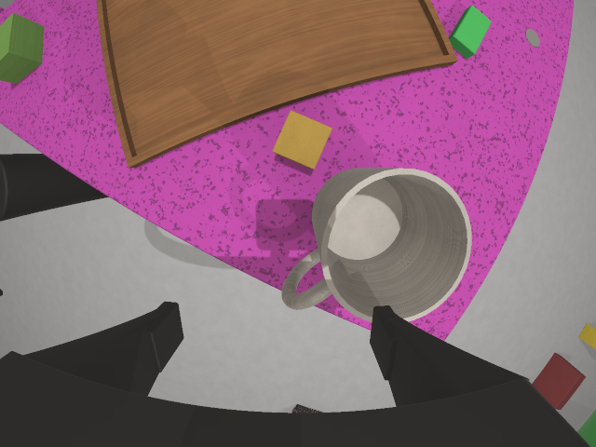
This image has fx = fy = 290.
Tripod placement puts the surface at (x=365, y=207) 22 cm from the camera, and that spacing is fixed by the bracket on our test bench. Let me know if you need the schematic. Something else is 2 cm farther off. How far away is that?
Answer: 24 cm
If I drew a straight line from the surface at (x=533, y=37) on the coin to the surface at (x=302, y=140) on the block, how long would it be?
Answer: 27.9 cm
